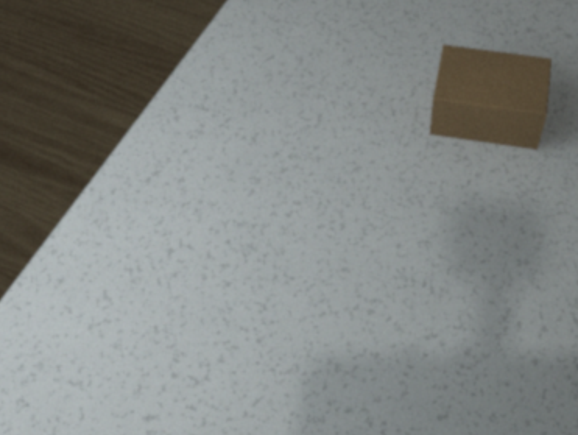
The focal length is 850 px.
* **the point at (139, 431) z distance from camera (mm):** 449
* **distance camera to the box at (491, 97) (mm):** 502
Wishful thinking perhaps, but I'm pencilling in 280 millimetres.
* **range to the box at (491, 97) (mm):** 502
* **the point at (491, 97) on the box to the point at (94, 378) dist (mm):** 278
